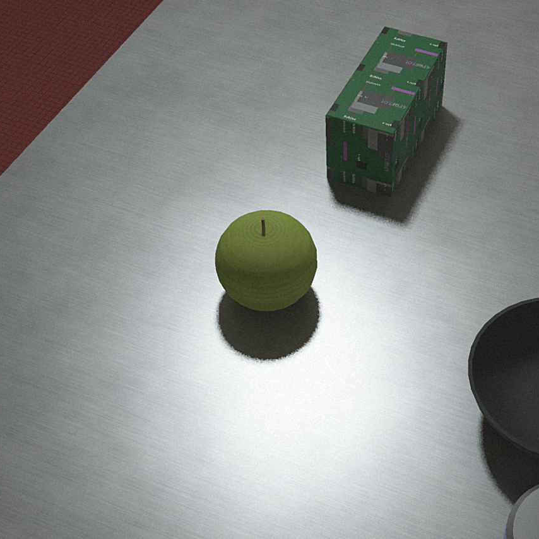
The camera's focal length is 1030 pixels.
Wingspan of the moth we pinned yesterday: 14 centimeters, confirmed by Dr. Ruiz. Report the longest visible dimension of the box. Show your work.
Distance from the camera ≈ 91.2 cm
Edge pixels: (343, 182), (424, 36)
Size in the image = sqrt((424 - 343)^2 + (182 - 36)^2) = 167 px
Physical size = distance from the camera * size in the image / focal length = 91.2 * 167 / 1030 = 14.8 cm
